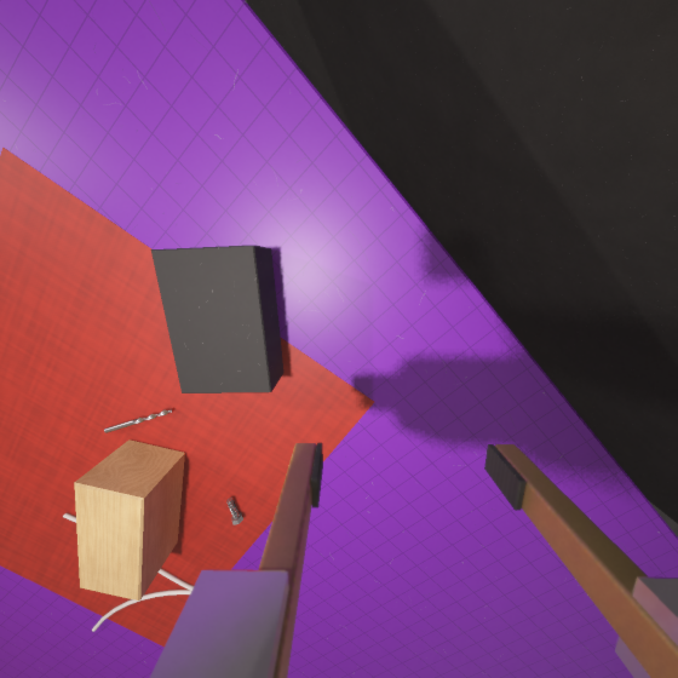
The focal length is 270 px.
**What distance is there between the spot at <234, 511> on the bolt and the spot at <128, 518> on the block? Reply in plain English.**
I get 8.2 centimetres.

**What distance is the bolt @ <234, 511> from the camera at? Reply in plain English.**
24.7 centimetres, roughly.

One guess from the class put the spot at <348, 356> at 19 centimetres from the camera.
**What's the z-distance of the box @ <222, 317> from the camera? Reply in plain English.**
16.8 centimetres from the camera.

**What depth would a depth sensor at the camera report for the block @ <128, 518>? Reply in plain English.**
It's roughly 19.7 centimetres from the lens.

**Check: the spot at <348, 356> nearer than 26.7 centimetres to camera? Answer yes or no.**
yes

